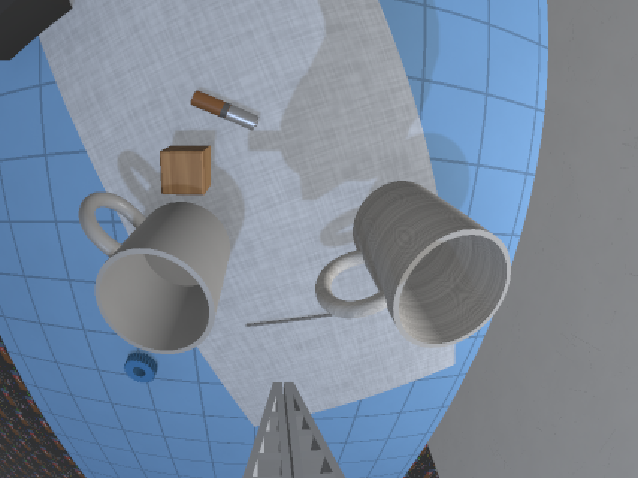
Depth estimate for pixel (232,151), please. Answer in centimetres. 21
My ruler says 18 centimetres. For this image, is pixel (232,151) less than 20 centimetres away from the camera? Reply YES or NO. YES.
